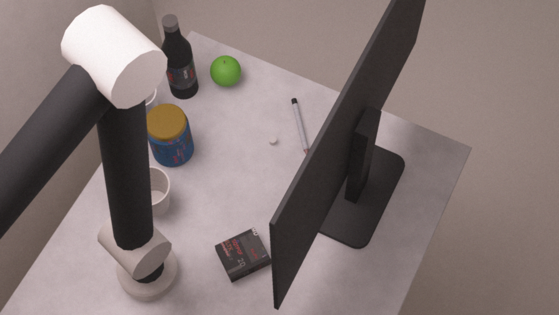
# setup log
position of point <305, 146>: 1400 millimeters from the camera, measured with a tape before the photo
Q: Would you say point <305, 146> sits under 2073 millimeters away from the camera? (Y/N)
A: Y.
